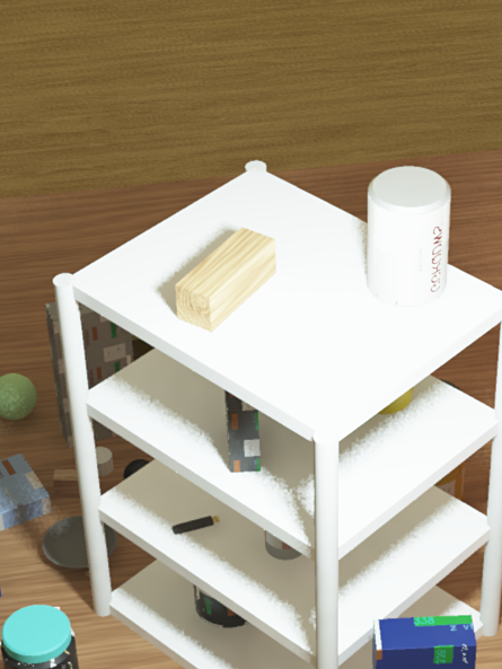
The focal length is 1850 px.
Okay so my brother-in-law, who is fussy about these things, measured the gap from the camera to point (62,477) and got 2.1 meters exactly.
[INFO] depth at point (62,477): 2.1 meters
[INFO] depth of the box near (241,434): 1.67 meters
